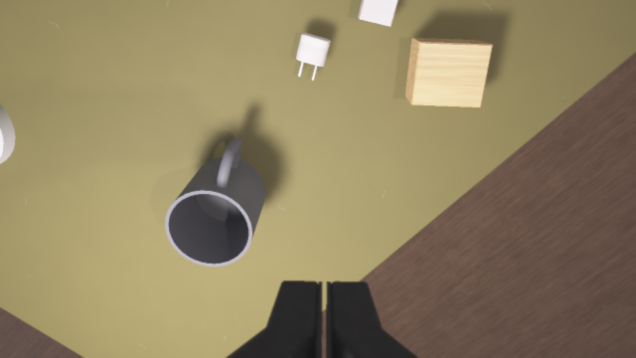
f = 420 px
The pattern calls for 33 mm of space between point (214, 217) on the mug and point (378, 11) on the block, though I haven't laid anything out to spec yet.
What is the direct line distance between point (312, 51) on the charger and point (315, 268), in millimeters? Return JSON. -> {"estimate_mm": 245}
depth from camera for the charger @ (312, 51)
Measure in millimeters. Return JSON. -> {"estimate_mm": 364}
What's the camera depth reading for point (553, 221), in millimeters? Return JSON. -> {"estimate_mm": 1480}
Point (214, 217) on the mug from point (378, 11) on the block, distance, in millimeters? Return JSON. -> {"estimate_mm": 266}
